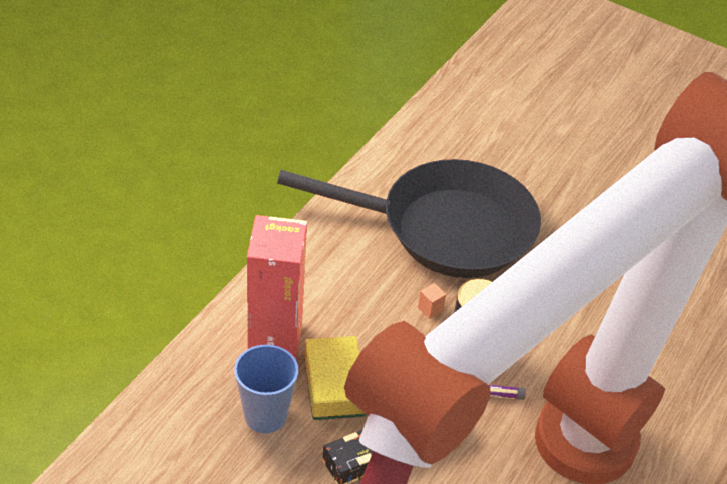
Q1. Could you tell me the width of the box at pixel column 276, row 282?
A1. ~0.07 metres.

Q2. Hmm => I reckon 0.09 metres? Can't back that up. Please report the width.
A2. ~0.07 metres.

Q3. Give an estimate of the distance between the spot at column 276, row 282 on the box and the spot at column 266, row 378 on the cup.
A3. ~0.14 metres.

